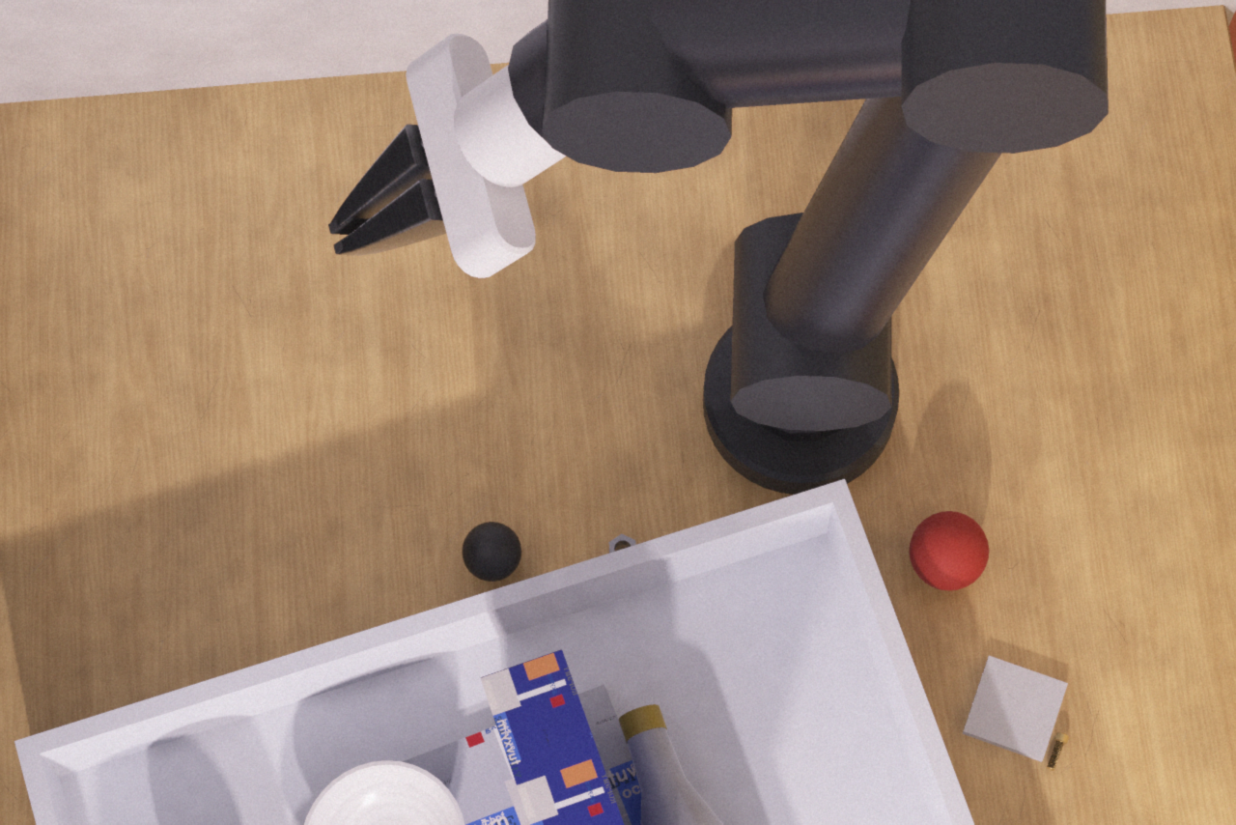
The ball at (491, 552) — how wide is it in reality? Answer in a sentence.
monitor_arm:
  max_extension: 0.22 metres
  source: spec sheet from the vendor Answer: The true width of the ball at (491, 552) is 0.04 metres.
